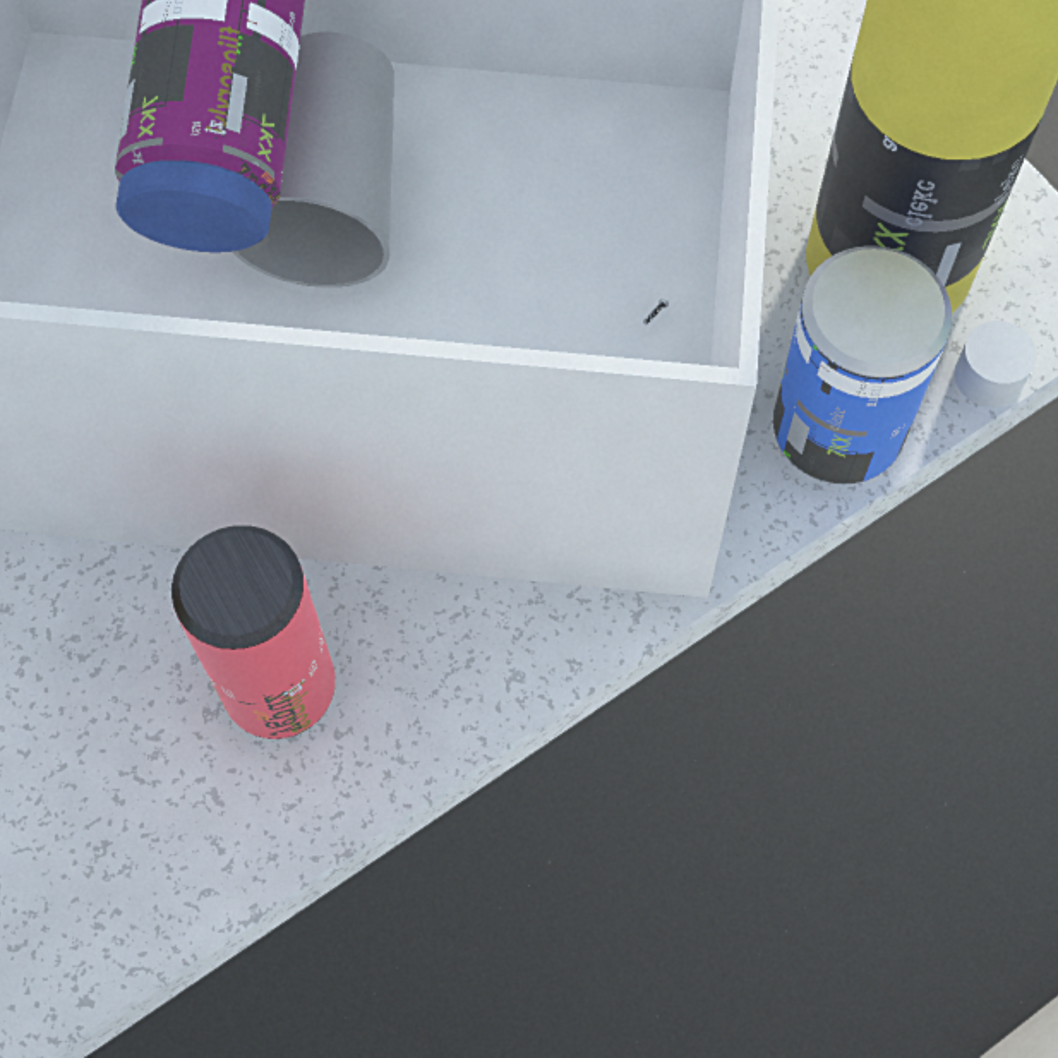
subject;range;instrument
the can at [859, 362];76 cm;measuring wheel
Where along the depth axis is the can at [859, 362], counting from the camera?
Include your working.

Depth = 76.0 cm, as given
Answer: 76.0 cm
